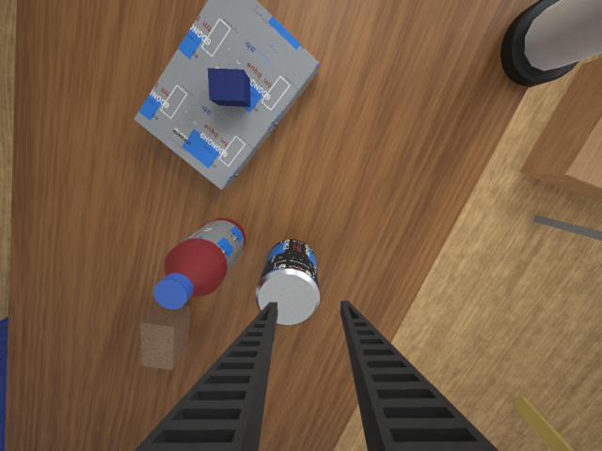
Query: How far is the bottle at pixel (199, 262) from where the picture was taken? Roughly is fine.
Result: 25 centimetres
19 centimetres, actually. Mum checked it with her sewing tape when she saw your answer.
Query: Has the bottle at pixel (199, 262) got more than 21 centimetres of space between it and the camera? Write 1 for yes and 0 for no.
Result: 0
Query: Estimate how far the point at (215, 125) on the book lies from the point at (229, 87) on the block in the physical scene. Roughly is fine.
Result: 4 centimetres
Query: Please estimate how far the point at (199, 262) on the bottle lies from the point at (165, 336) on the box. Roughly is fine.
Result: 15 centimetres
